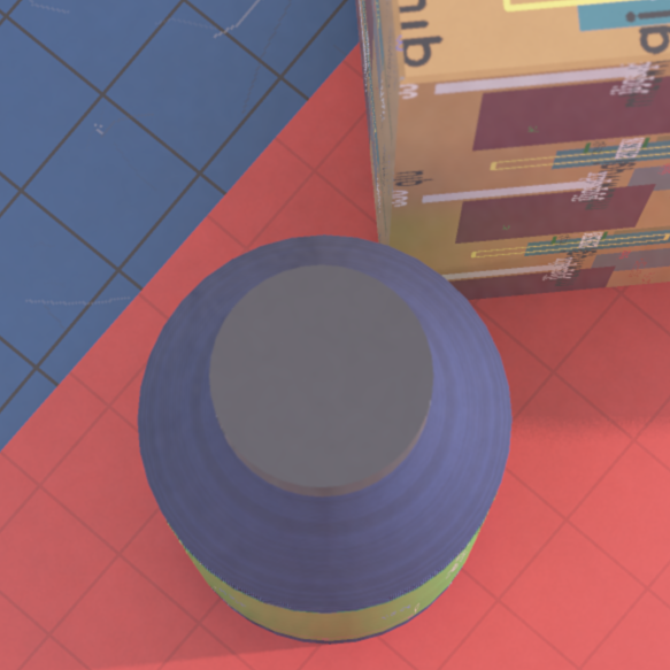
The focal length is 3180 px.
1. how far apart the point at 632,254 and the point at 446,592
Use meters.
0.074
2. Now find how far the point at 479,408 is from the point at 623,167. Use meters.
0.043
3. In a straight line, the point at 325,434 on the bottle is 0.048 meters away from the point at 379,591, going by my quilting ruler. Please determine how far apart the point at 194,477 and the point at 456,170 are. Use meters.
0.056
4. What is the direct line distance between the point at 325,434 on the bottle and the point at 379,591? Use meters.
0.048
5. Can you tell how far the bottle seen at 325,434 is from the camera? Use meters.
0.403
